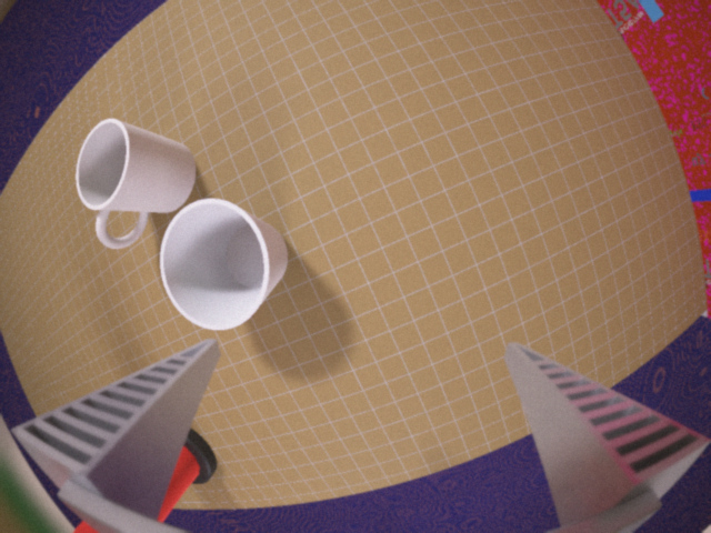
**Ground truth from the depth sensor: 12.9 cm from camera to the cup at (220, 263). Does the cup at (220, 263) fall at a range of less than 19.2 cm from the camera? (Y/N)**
Y

